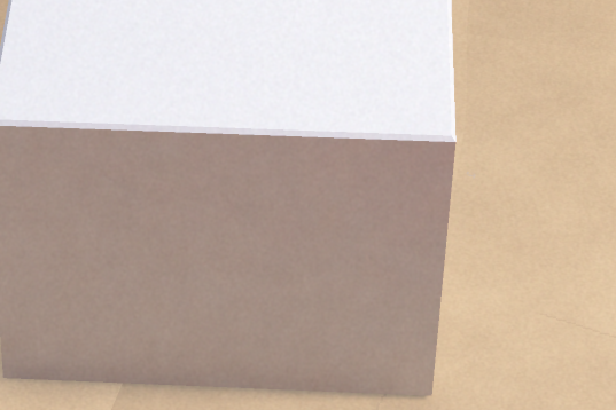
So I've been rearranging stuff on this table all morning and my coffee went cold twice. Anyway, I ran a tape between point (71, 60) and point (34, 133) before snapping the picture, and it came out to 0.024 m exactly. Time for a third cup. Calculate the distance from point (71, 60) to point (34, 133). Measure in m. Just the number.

0.024

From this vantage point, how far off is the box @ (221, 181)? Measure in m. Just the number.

0.553

